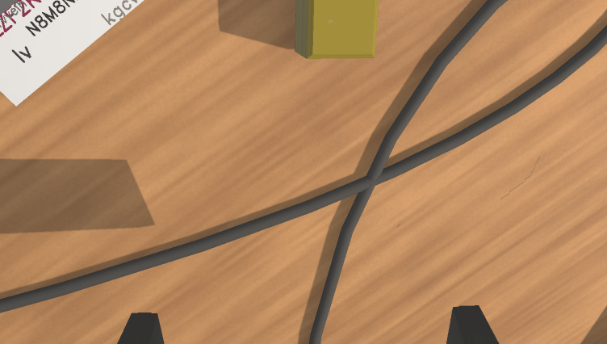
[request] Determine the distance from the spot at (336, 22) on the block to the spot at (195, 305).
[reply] 106 mm.
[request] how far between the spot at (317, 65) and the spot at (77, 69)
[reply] 70 mm.
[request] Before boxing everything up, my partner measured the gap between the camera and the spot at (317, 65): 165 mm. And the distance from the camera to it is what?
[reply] 165 mm.
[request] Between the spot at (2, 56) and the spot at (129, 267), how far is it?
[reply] 72 mm.
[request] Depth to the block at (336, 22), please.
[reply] 142 mm.
